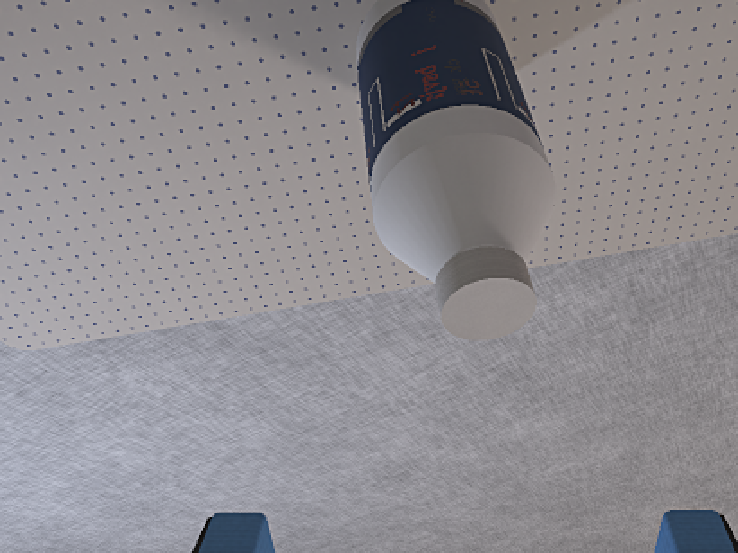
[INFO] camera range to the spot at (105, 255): 38.5 cm
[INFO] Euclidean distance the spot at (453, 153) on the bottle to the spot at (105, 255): 24.6 cm
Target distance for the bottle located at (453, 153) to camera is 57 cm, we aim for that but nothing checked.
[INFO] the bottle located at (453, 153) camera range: 21 cm
